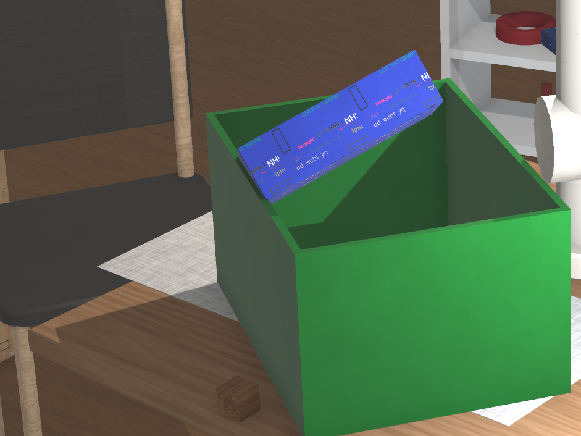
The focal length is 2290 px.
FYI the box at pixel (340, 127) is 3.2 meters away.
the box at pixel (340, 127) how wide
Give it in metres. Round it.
Approx. 0.1 meters
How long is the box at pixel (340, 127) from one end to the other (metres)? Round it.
Approx. 0.3 meters
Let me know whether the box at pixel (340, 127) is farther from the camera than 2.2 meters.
Yes
